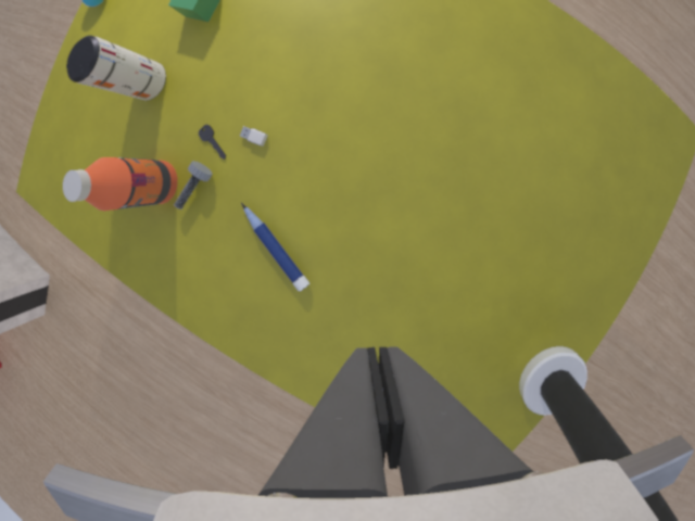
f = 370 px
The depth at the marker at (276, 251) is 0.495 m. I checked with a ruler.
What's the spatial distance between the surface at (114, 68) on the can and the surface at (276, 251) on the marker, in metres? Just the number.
0.339
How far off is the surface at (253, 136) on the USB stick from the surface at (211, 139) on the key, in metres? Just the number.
0.072
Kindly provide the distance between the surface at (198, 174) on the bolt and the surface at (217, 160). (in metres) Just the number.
0.041
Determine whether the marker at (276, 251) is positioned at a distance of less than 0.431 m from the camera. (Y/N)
N
